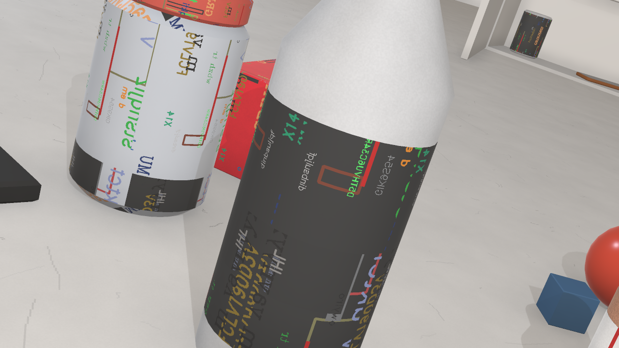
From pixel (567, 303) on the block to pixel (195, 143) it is 22.4 centimeters.
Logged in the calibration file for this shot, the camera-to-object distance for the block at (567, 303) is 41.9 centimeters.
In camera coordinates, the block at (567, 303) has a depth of 41.9 centimeters.
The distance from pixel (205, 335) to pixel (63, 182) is 15.9 centimeters.
